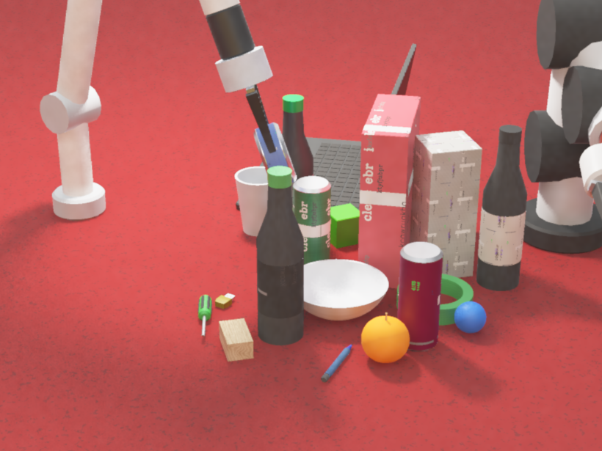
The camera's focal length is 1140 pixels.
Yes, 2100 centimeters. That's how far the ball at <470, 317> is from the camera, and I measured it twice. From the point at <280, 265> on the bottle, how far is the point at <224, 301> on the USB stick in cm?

~17 centimeters

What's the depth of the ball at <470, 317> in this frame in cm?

I think there's been a mix-up: it looks like 147 centimeters, not 2100 centimeters.

